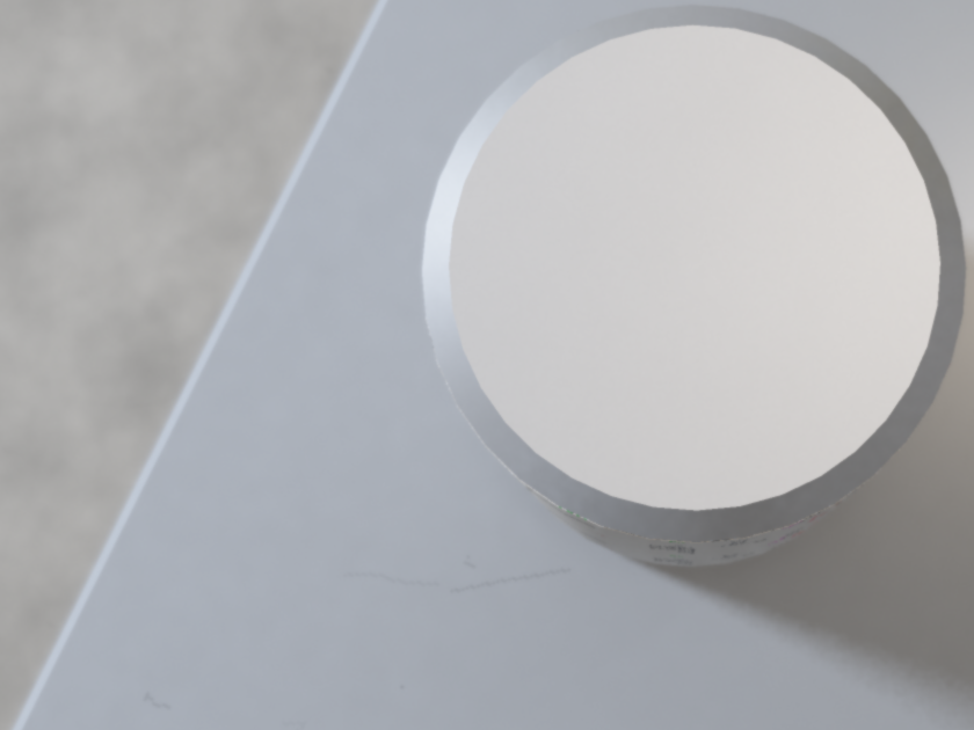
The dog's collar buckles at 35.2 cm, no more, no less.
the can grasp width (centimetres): 7.3
